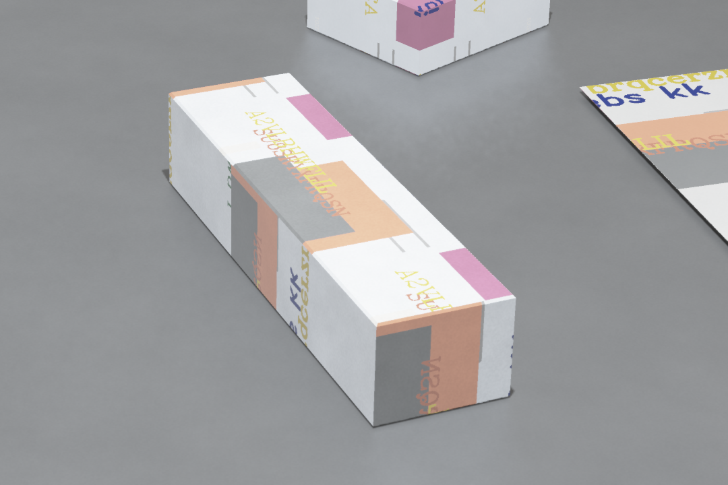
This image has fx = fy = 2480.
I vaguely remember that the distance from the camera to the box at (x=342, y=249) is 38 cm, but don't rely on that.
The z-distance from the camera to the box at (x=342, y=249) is 78.5 cm.
